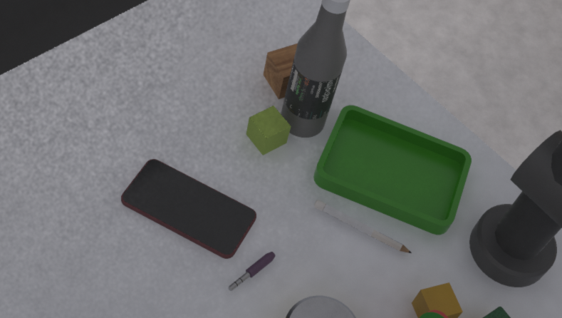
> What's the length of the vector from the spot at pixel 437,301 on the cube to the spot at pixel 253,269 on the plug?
8.3 in
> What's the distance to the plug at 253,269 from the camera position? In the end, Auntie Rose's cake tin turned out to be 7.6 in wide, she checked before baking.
35.7 in
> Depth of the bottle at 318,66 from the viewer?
36.2 in
